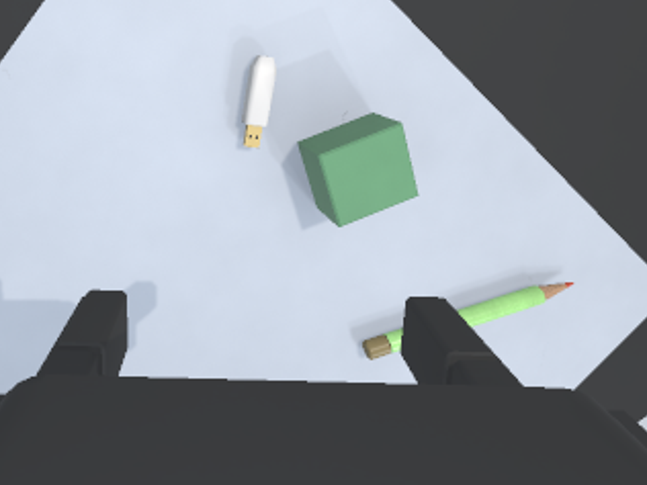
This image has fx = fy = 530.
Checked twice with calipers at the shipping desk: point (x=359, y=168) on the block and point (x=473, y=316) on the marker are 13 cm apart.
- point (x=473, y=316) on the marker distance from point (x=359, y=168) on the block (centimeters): 13
